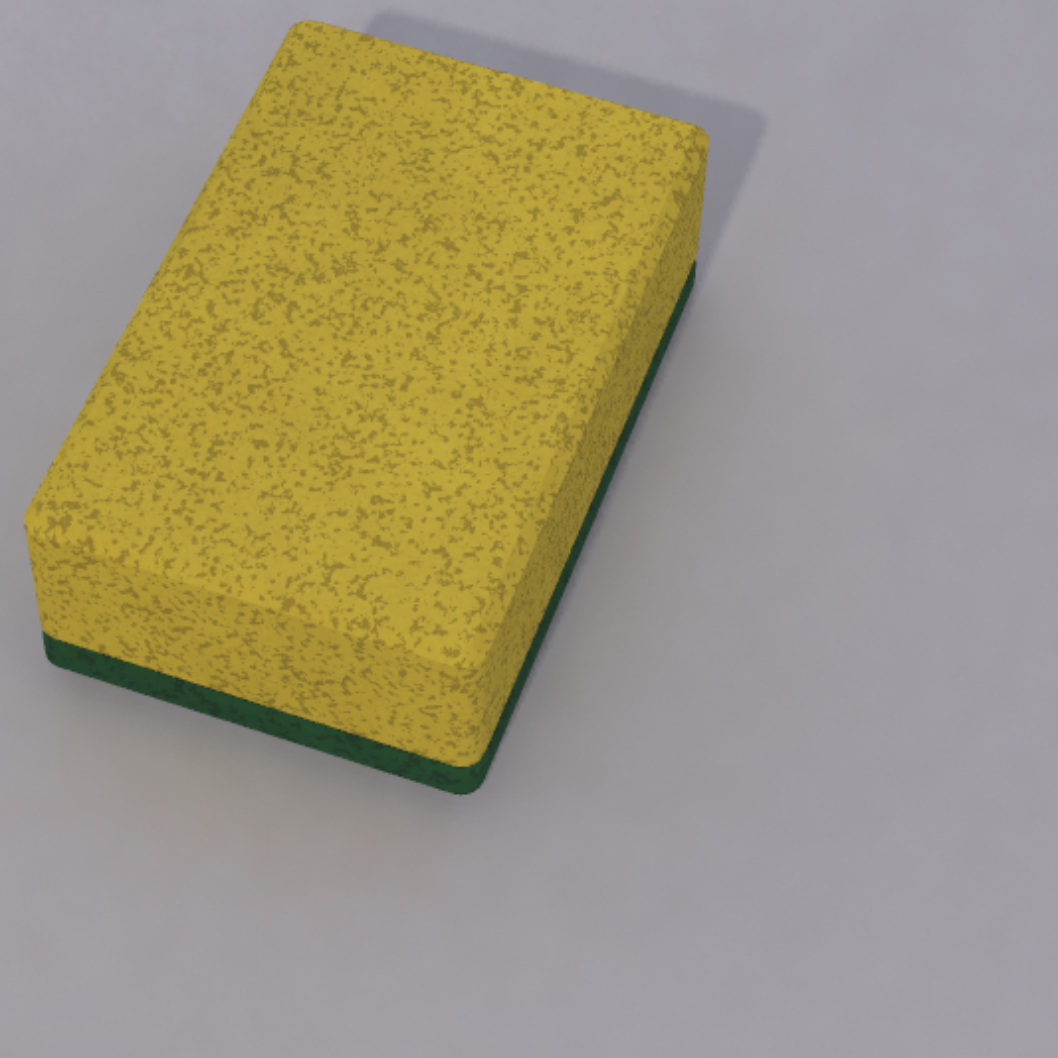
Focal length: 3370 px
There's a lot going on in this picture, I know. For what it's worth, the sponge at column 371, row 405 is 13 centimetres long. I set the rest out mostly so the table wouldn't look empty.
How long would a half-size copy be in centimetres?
That comes to 6.5 centimetres.
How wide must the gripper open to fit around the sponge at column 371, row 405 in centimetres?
8.9 centimetres
